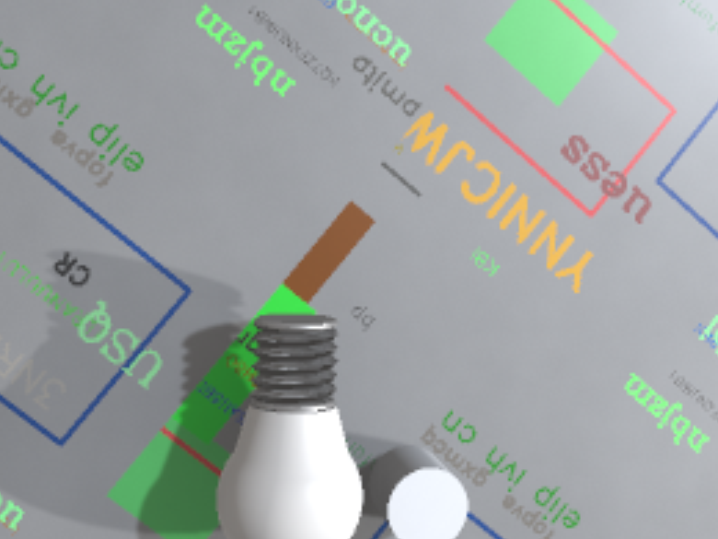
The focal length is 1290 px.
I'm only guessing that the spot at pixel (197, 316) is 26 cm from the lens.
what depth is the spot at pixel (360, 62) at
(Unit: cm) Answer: 40.7 cm
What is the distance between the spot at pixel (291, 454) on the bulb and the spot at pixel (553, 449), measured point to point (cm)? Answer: 10 cm
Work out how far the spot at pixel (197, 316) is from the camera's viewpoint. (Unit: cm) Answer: 40.6 cm
